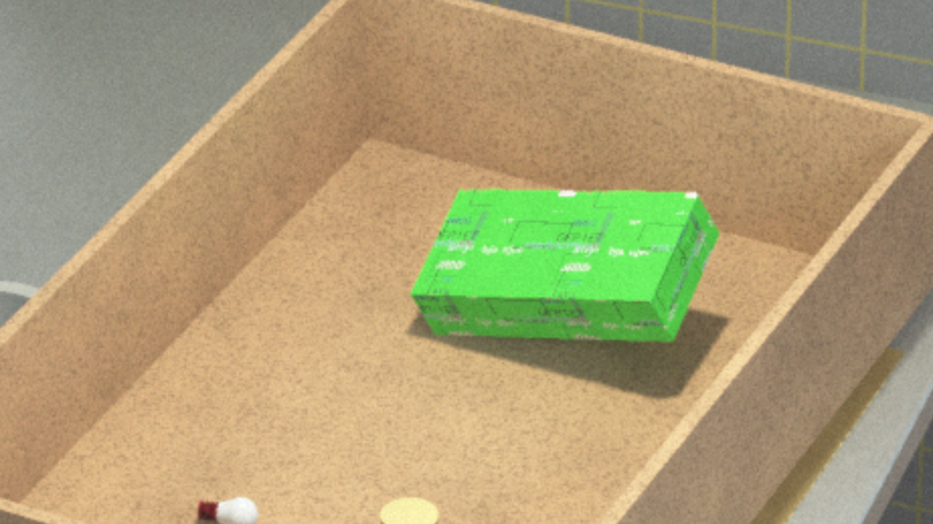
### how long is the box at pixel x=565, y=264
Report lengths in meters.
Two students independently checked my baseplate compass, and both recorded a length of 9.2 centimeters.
0.18m

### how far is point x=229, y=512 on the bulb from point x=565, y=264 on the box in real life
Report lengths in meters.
0.27m

